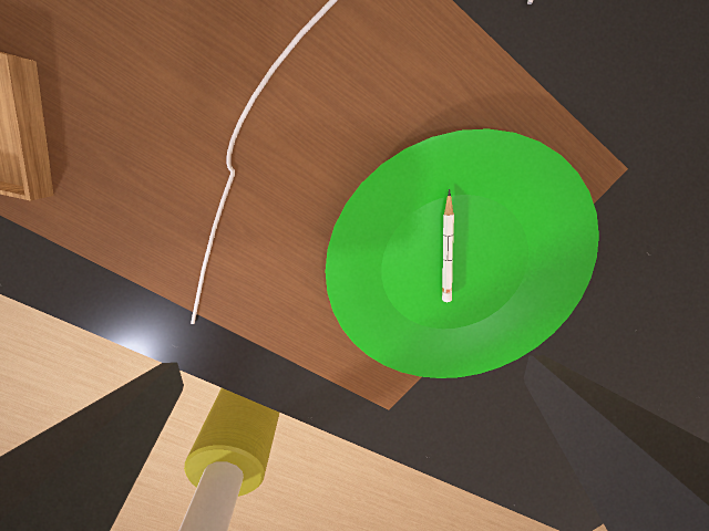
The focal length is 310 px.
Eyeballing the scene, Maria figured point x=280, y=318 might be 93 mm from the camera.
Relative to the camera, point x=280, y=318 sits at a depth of 292 mm.
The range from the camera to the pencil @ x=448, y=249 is 252 mm.
